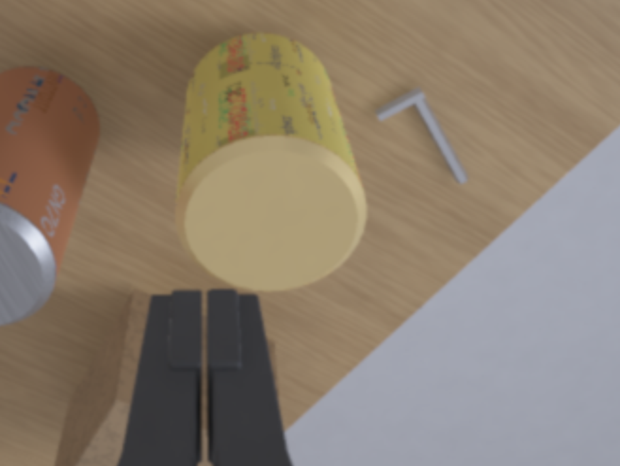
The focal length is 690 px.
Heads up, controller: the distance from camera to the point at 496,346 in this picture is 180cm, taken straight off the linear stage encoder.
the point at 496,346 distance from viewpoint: 180cm
